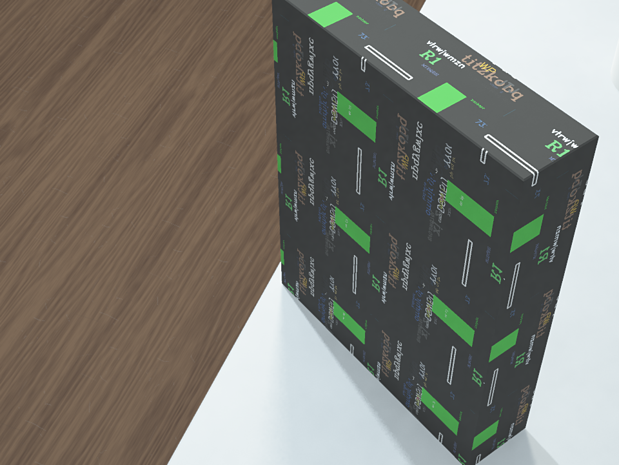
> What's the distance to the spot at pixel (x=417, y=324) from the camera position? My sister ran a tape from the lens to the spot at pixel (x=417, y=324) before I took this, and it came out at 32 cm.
32 cm
